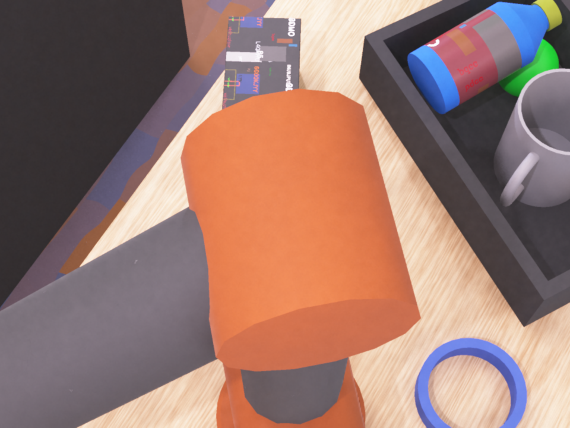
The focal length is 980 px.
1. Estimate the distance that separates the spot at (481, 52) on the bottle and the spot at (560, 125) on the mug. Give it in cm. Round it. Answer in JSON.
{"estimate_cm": 13}
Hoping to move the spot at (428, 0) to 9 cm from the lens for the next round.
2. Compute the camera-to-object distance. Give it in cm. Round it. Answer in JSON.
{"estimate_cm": 104}
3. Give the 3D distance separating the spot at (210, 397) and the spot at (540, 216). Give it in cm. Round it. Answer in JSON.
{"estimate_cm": 35}
